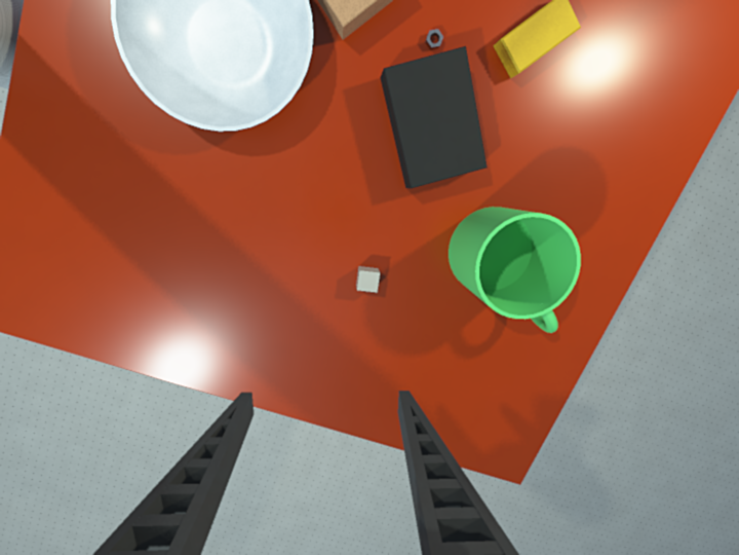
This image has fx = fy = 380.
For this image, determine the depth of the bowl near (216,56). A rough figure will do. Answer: 0.32 m
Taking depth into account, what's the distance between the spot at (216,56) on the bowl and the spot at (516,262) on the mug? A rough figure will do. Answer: 0.33 m
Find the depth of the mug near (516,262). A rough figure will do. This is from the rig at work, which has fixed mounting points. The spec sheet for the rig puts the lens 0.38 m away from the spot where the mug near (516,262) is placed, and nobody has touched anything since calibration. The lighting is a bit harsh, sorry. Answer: 0.38 m
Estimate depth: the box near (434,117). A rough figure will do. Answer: 0.32 m
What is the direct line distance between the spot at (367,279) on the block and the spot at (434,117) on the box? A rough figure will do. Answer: 0.15 m
